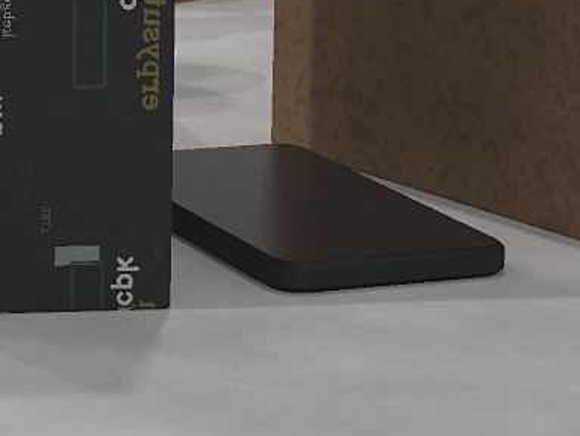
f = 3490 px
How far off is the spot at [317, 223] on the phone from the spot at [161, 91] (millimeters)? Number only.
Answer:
90
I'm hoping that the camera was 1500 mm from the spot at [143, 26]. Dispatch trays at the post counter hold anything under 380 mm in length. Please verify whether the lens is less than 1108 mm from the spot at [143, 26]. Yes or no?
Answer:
yes
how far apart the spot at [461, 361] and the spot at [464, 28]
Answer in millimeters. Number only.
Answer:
178
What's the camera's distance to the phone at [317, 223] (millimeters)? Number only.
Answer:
934
